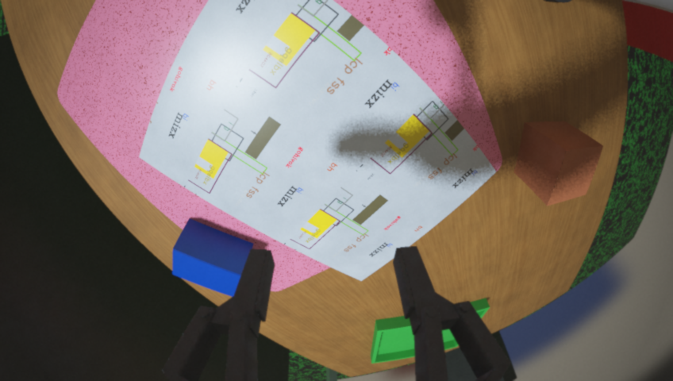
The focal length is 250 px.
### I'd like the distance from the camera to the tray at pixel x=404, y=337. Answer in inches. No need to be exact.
17 in

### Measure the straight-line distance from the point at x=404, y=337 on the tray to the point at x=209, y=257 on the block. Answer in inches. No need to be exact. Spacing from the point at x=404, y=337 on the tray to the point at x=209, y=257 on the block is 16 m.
About 16 in, going by the photo. Is 16 m a typo?

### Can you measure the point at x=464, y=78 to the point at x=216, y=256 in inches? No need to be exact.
11 in

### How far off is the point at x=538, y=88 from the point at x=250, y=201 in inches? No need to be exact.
12 in

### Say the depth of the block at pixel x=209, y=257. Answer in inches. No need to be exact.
9 in

